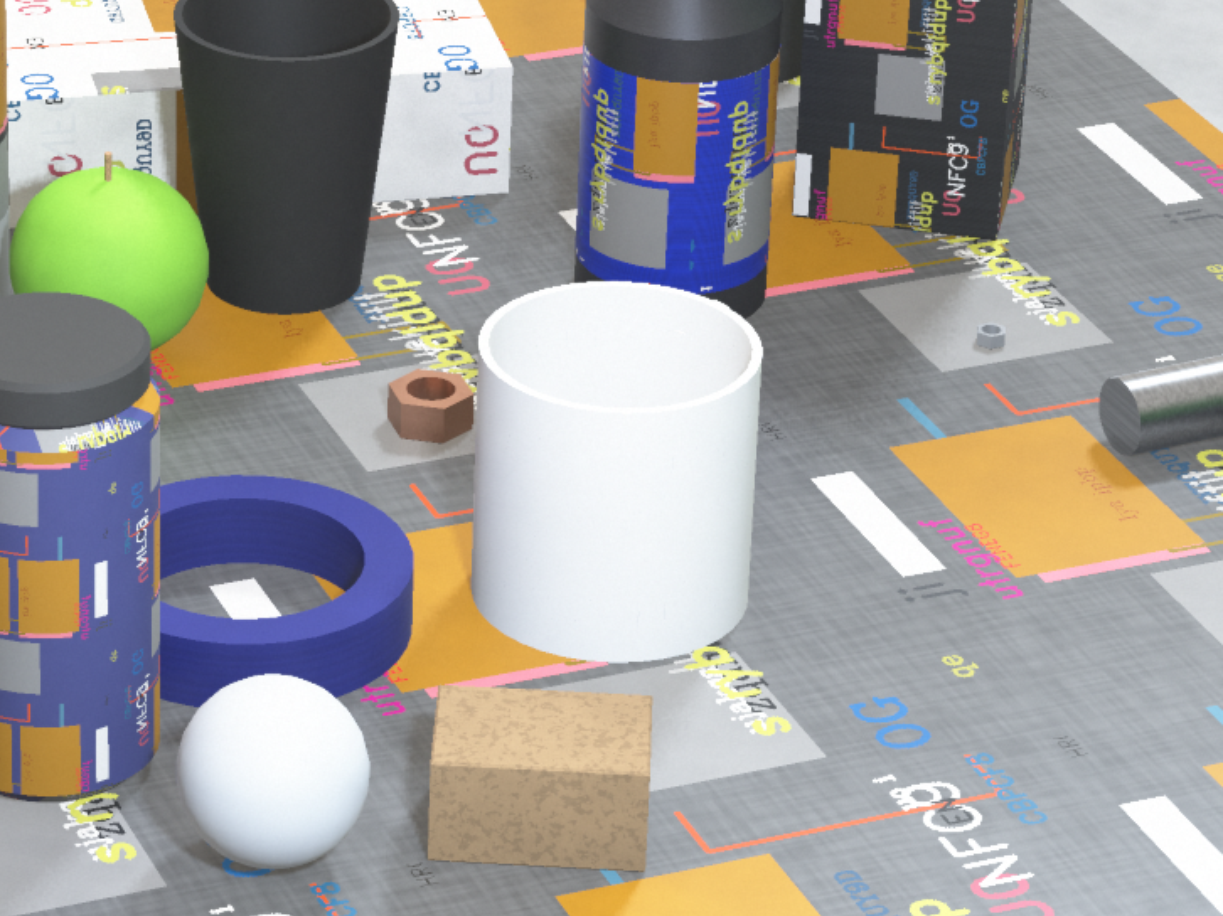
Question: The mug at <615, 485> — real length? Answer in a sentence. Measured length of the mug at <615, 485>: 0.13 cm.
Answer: 0.13 cm can't be right. It looks like about 0.13 m.

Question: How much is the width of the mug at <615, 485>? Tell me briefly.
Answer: Something like 0.09 m.

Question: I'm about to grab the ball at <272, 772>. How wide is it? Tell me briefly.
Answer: About 0.06 m.

